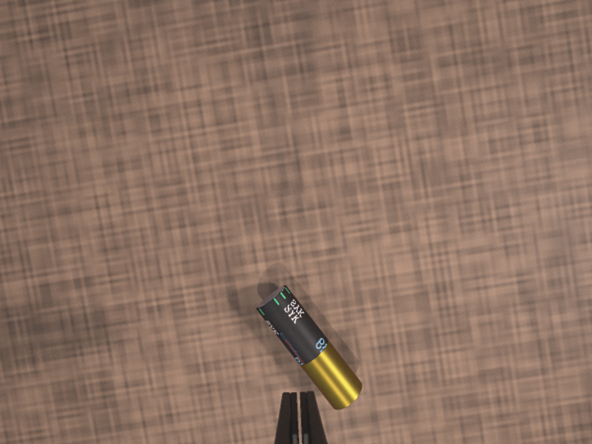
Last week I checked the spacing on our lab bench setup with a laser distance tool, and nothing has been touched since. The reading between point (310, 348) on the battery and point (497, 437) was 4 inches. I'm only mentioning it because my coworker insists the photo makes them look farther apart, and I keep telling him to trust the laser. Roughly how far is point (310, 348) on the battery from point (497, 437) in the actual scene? 4 inches
